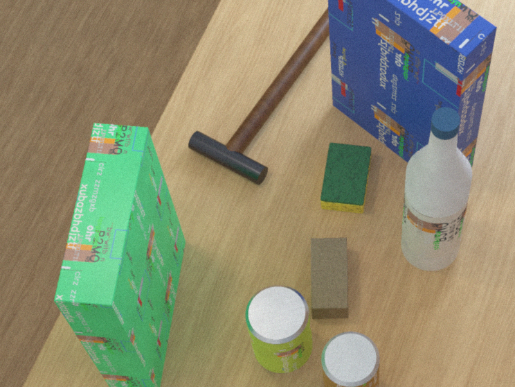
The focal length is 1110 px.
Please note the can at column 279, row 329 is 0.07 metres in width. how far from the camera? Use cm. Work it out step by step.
Physical size = 7.0 cm (your figure)
Edges: (249, 333), (310, 324)
Apparent size = √((310 − 249)² + (333 − 324)²) = 62 px
Depth = focal length × physical size / apparent size = 1110 × 7.0 / 62 = 125.3 cm
